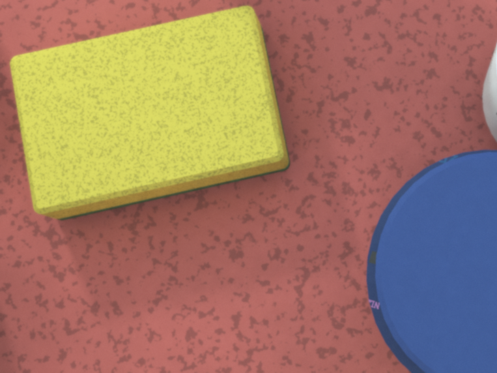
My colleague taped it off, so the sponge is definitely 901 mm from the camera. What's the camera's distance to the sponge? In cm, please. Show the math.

Depth = 90.1 cm (given)
There's nothing to calculate: the depth is 90.1 cm.
